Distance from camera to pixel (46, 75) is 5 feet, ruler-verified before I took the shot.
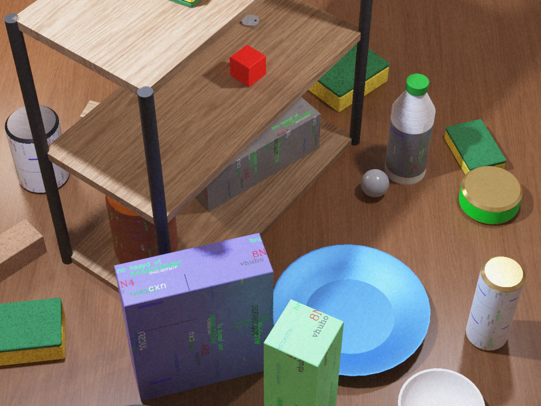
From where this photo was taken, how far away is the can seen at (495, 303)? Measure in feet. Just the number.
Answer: 3.8
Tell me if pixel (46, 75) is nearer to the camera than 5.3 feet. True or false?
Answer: true
